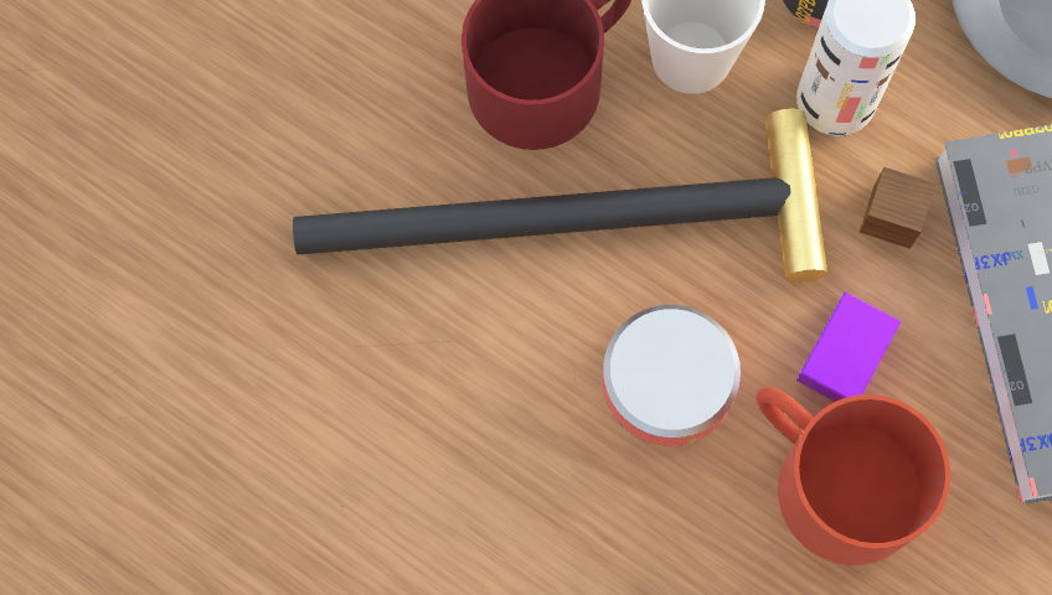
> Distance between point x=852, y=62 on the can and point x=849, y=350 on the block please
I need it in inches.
7.1 inches
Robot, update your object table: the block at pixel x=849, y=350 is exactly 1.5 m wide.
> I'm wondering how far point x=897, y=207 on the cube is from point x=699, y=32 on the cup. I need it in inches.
7.2 inches
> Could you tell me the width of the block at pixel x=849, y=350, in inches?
Roughly 1.5 inches. The 1.5 m figure must have the wrong number or unit.
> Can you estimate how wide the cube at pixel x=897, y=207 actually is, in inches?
1.4 inches
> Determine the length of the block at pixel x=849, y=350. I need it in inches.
2.6 inches
